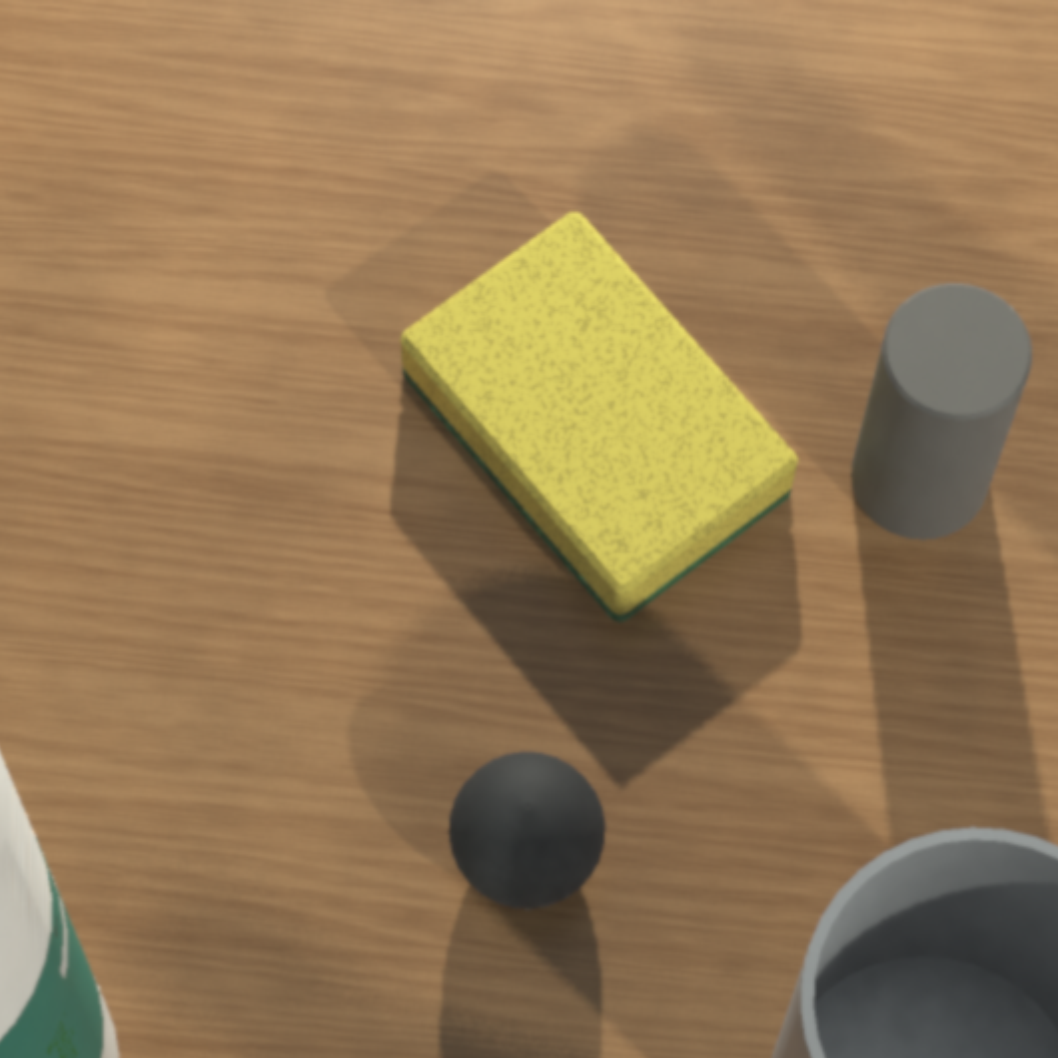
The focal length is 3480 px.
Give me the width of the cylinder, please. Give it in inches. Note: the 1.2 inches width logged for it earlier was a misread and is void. 1.5 inches
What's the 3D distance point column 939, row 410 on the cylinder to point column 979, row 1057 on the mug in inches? 6.9 inches
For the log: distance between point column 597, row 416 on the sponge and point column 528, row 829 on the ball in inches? 5.1 inches
